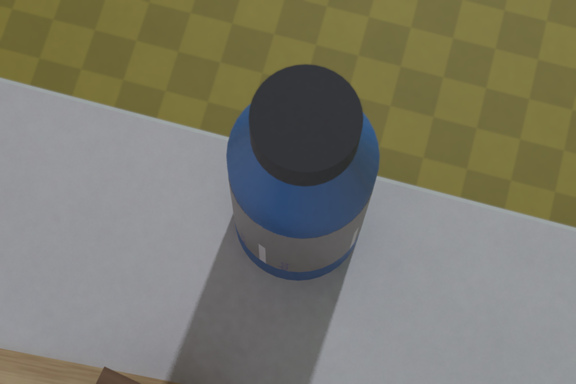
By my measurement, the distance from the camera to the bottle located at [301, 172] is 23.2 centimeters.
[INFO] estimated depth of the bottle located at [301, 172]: 23.2 centimeters
